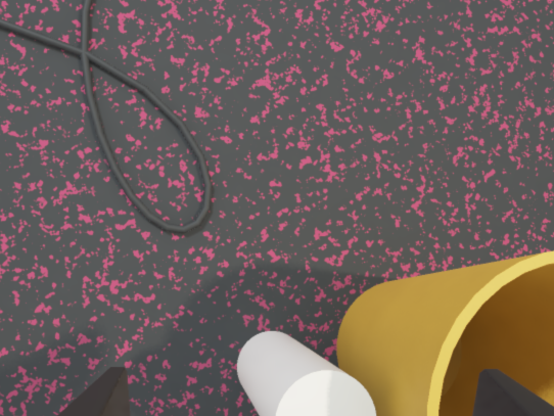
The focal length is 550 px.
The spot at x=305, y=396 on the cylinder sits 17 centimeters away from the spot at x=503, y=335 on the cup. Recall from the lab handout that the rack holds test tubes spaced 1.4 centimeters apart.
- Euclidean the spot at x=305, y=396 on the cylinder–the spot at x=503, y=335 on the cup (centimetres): 17
